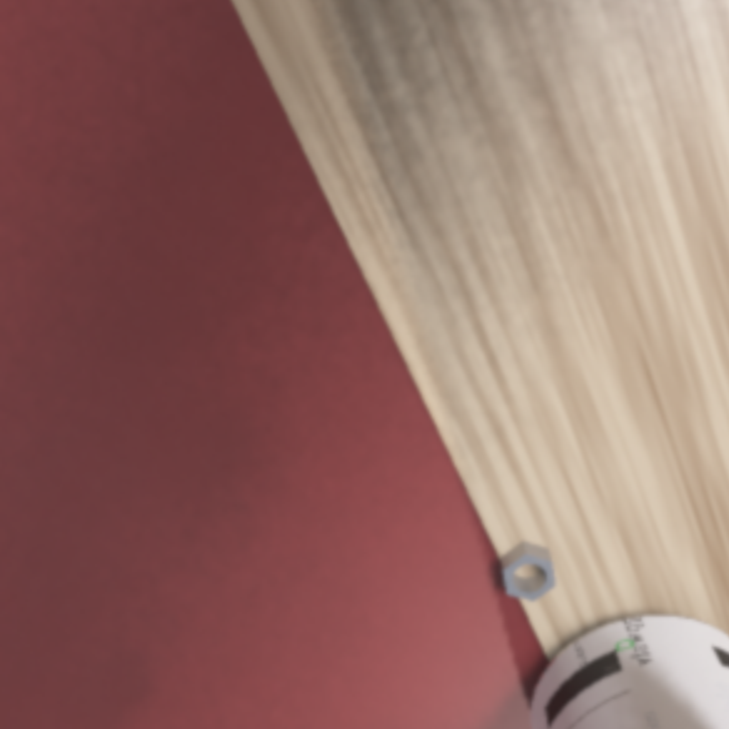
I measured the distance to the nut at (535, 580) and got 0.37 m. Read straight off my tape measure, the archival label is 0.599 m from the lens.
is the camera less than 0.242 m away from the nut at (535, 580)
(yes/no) no
